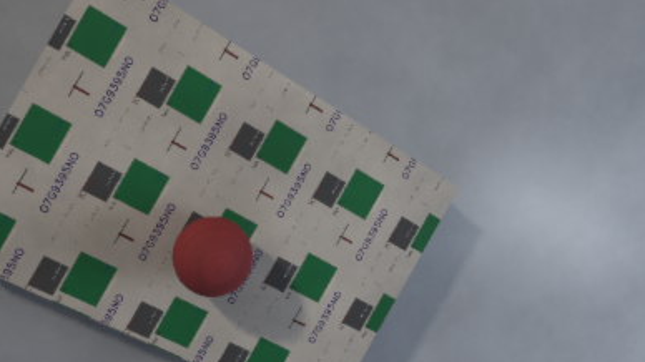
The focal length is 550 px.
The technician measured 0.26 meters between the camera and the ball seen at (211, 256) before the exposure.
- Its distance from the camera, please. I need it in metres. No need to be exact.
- 0.26 meters
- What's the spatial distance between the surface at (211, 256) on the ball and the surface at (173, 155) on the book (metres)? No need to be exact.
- 0.06 meters
